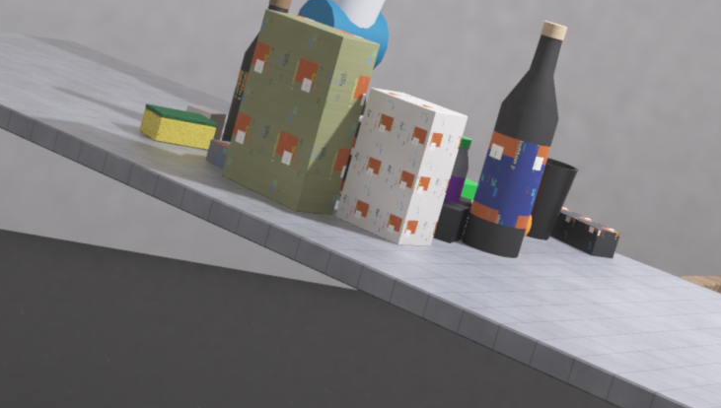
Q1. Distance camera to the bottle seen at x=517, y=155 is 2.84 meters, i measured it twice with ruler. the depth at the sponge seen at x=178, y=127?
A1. 3.07 meters

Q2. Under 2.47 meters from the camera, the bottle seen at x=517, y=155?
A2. No

